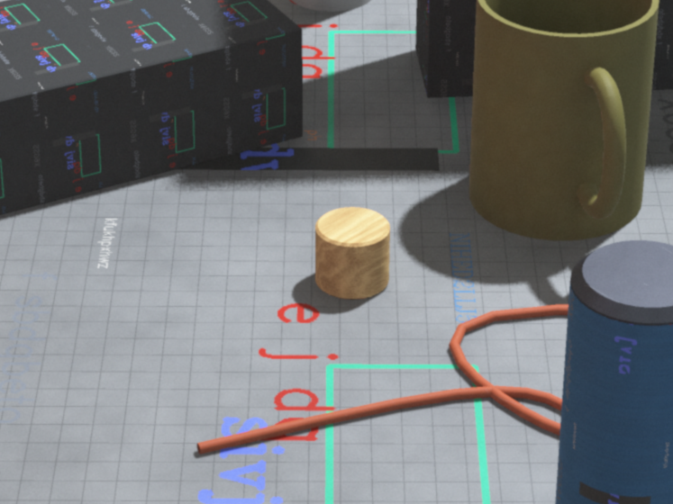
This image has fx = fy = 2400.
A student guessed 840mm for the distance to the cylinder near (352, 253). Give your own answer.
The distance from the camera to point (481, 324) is 1066mm.
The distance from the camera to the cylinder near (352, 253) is 1073mm.
